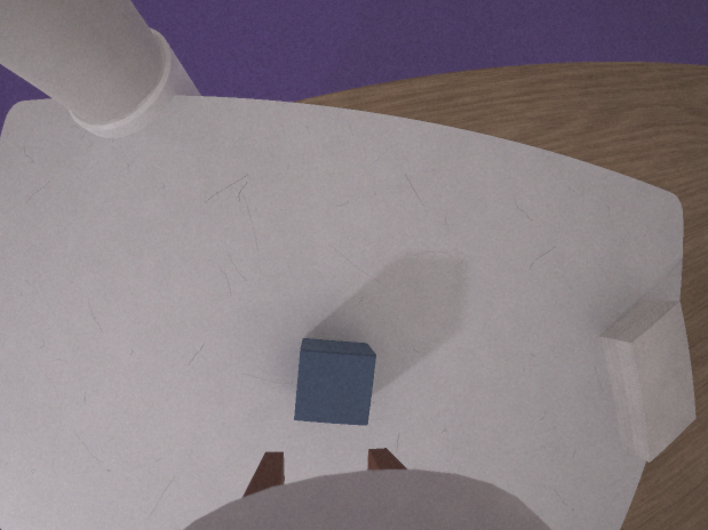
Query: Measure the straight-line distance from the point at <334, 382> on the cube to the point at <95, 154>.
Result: 232mm
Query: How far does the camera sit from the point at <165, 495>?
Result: 236mm
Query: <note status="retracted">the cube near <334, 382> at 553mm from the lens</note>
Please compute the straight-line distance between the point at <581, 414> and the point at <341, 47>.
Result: 1186mm
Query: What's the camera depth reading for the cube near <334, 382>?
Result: 209mm
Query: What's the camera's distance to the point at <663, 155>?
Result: 285mm
